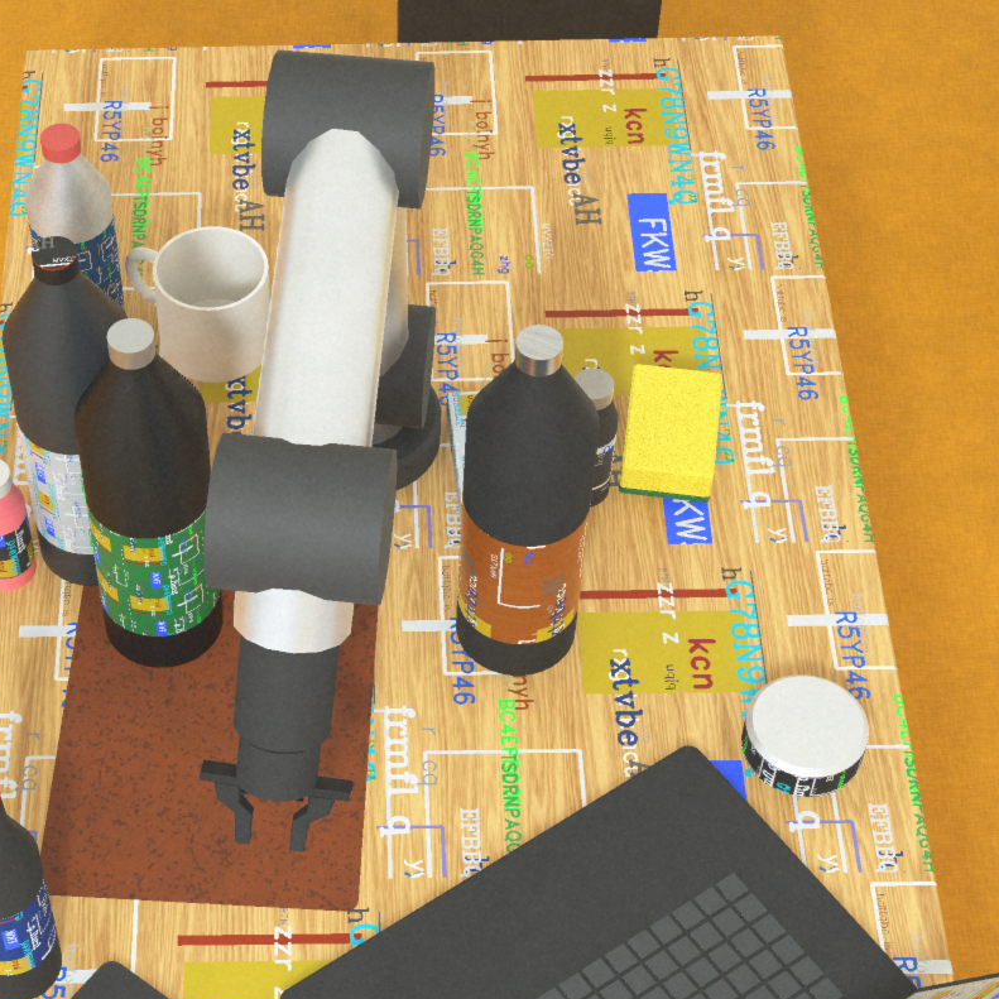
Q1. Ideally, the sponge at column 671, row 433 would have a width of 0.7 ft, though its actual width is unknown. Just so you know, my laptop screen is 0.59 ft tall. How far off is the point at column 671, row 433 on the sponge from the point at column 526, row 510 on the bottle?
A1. 0.9 ft

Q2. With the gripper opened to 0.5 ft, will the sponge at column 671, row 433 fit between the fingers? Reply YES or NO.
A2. YES

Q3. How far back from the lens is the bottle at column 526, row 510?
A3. 5.2 ft

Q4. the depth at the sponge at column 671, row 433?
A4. 6 ft

